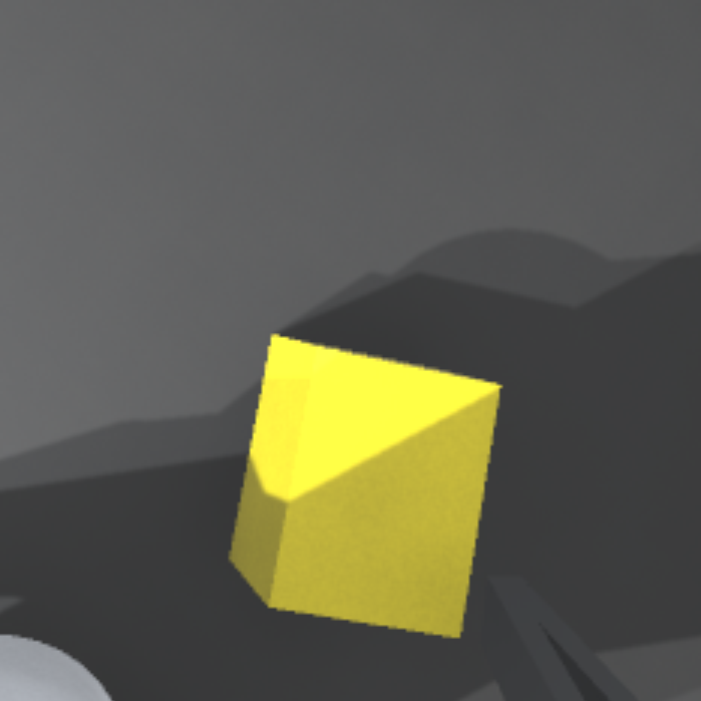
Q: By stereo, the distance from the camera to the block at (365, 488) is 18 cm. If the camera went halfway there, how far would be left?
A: 9 cm
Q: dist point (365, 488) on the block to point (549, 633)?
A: 3.5 cm
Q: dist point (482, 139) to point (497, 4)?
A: 3 cm
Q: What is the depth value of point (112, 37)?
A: 18.2 cm
